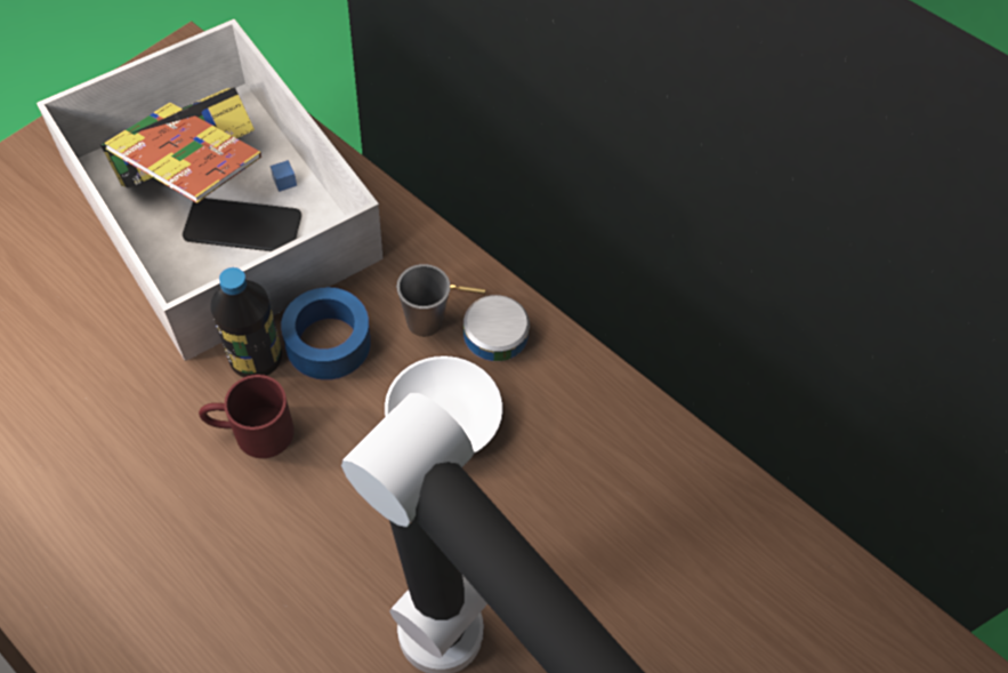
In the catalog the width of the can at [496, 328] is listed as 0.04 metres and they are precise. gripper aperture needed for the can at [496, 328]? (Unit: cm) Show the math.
True span = 4.0 cm (as stated)
Answer: 4.0 cm
